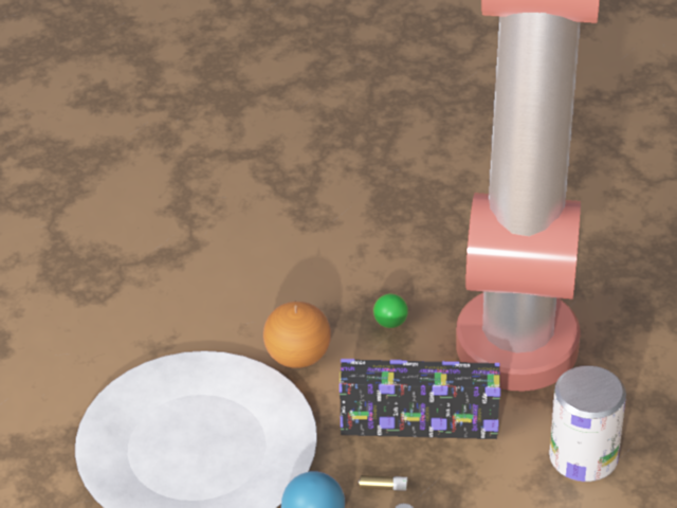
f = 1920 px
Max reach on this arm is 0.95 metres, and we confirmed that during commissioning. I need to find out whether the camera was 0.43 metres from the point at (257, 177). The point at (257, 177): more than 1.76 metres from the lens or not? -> yes
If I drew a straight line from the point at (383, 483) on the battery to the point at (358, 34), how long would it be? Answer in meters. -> 0.8
